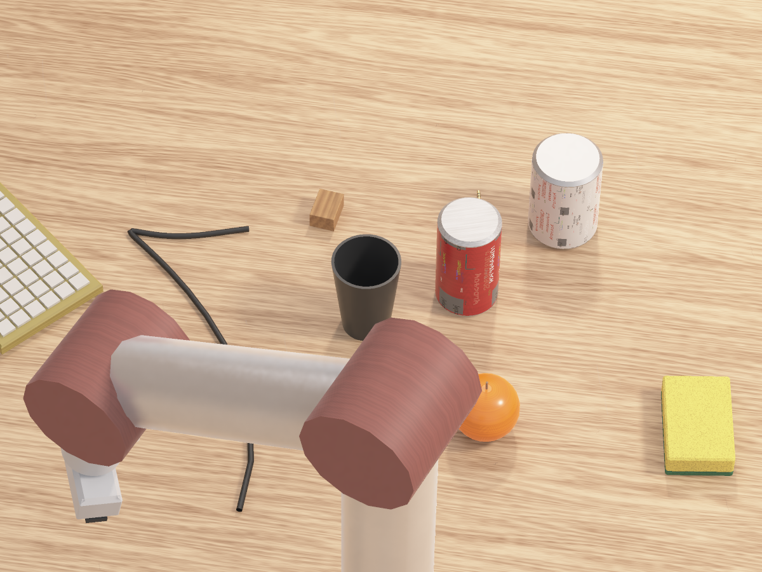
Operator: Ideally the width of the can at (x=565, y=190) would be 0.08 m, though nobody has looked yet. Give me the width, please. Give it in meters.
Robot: 0.07
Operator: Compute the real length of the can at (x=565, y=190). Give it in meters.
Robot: 0.13
